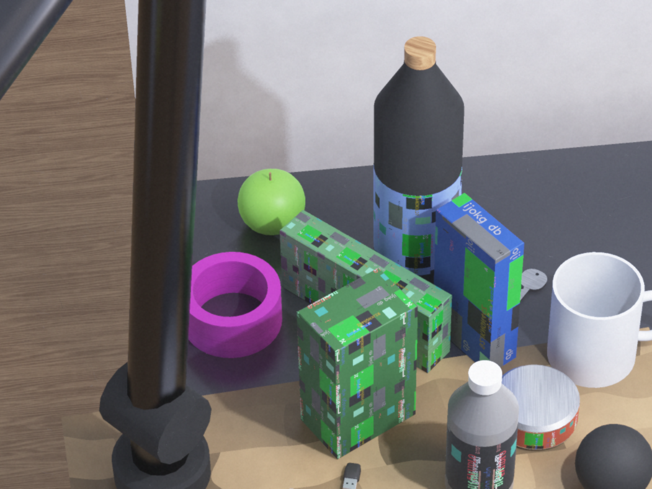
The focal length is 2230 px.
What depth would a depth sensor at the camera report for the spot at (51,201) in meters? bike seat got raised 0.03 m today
It's roughly 3.29 m from the lens.
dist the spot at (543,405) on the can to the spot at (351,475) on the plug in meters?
0.2 m or so.
